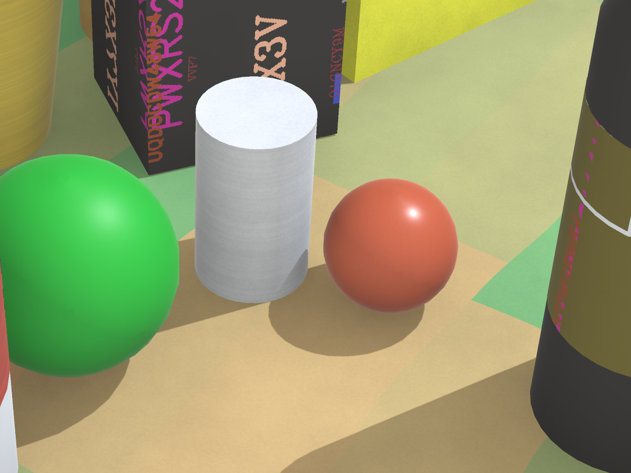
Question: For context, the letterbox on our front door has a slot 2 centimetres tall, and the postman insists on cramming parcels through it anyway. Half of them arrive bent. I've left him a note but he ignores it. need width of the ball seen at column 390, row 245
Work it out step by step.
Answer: Depth: about 55.5 cm
Opposite edges: (330, 275), (450, 216)
Size in the image = sqrt((450 - 330)^2 + (275 - 216)^2) = 134 px
Focal length: about 1770 px
True size = depth * size in the image / focal length = 55.5 * 134 / 1770 = 4.2 cm
